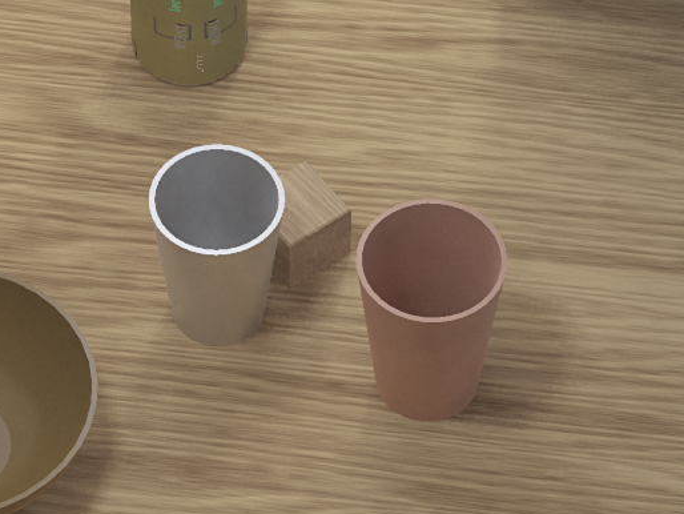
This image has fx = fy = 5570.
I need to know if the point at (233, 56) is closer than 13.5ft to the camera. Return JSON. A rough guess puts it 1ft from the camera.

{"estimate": true}

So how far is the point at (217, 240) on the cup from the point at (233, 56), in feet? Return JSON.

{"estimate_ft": 0.5}

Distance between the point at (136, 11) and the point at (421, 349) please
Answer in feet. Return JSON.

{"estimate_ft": 1}

